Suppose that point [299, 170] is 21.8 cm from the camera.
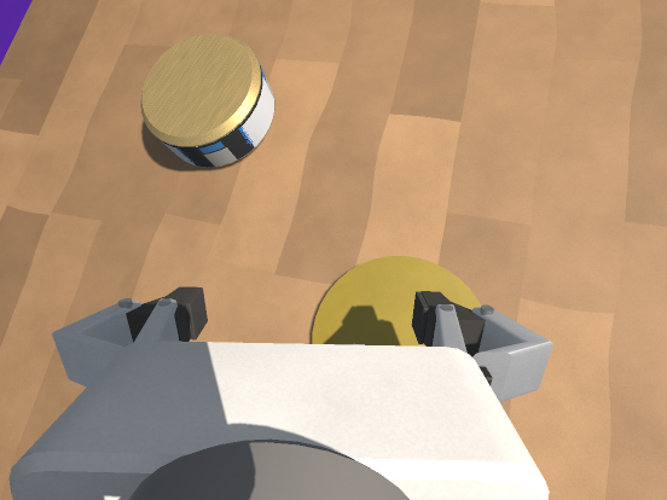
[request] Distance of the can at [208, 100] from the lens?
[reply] 20.2 cm.
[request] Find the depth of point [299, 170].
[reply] 21.8 cm.
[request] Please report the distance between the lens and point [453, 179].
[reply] 19.9 cm.
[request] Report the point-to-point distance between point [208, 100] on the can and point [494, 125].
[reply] 17.2 cm.
